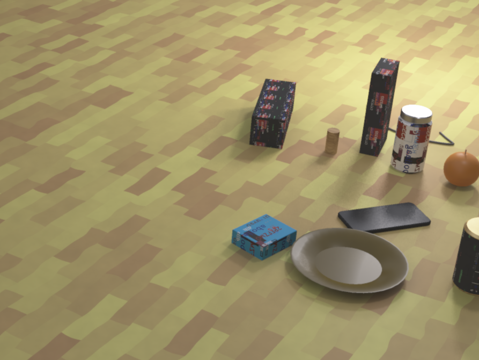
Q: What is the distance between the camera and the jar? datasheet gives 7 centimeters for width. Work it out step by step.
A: Real size ≈ 7.0 cm (as stated)
Opposite edges: (395, 136), (428, 142)
Size in pixels = √((428 - 395)² + (142 - 136)²) = 34 px
Focal length ≈ 960 px
Distance = focal length × real size / size in pixels = 960 × 7.0 / 34 = 197.6 cm
